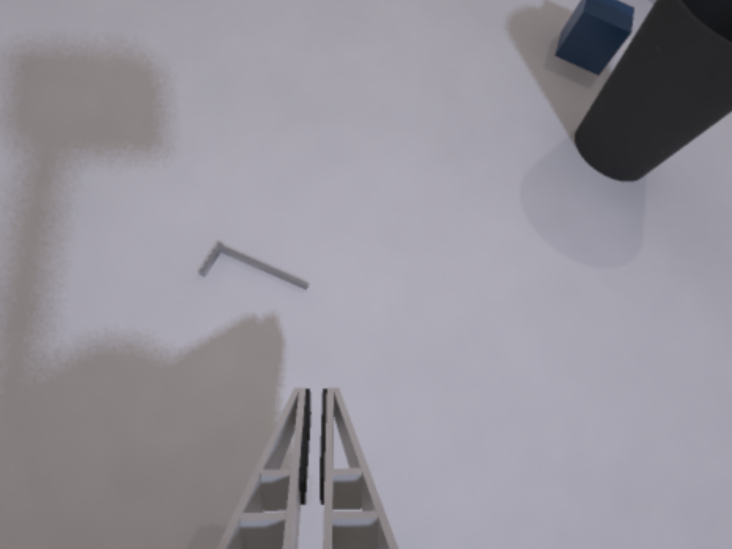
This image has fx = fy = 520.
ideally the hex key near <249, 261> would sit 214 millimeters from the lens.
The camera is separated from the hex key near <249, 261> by 206 millimeters.
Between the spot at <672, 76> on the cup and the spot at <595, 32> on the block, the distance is 106 millimeters.
